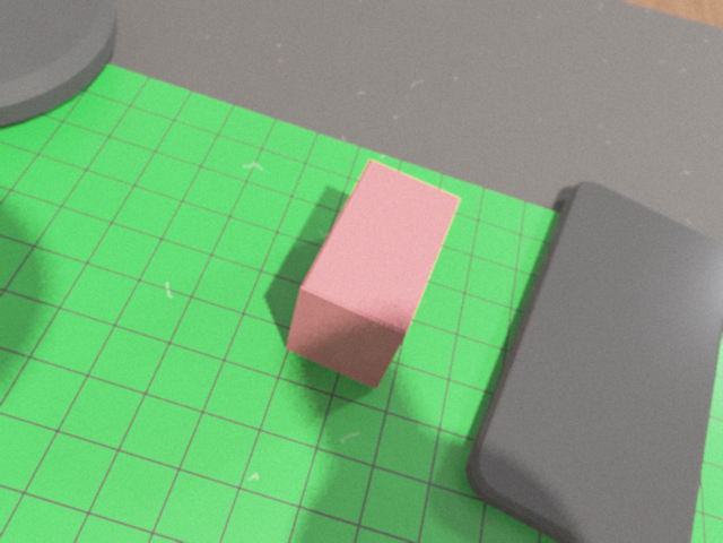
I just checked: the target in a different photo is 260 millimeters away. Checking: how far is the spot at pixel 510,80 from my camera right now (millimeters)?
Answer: 310 millimeters.
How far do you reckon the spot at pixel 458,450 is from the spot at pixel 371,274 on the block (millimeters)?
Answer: 63 millimeters.
